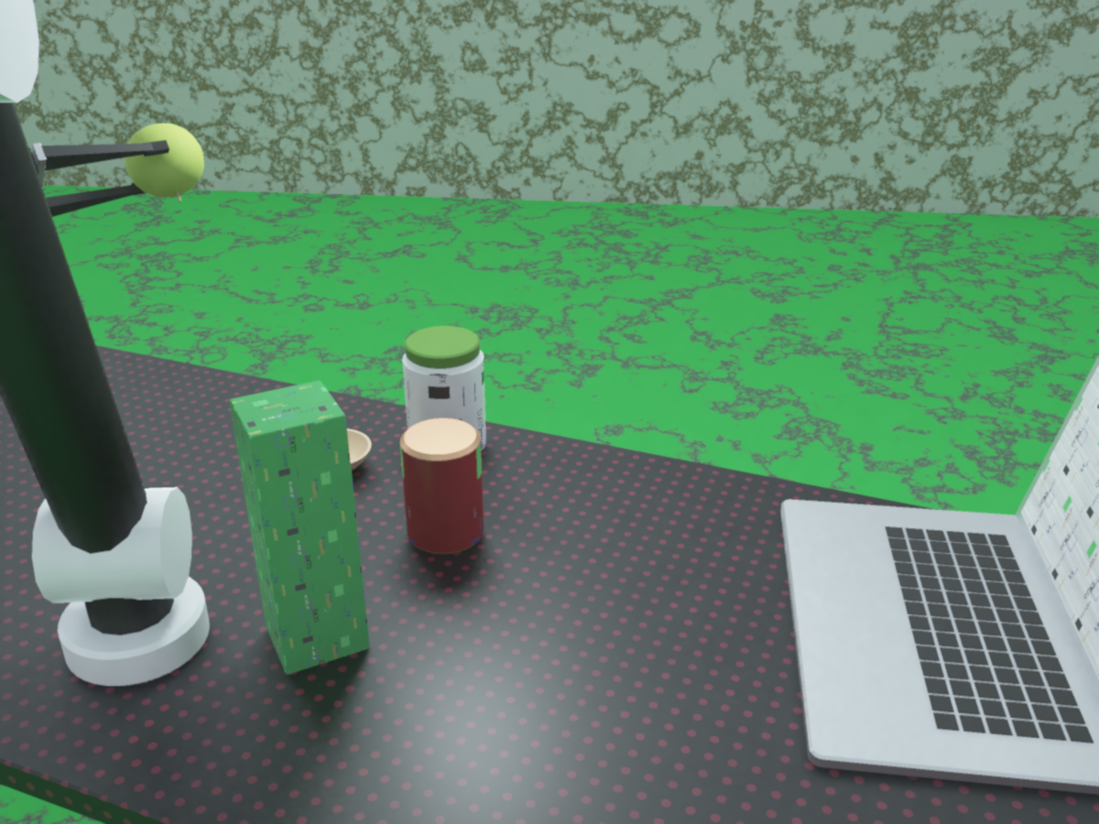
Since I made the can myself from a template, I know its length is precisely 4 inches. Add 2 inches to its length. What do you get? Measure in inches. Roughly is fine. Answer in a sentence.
Going by the figure you gave, it's 6 inches.
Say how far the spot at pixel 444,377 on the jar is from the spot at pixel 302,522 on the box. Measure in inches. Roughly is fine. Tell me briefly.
10 inches
